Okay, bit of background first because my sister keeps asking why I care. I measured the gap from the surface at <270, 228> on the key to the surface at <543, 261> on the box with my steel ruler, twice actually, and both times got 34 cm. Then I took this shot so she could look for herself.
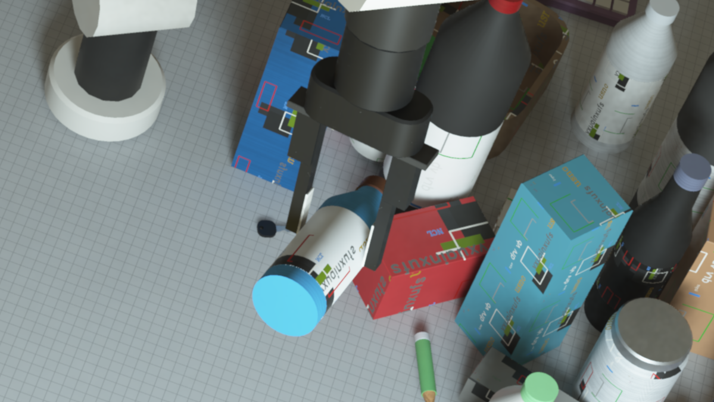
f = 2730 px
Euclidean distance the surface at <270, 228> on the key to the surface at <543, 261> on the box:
34 cm
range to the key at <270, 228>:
299 cm
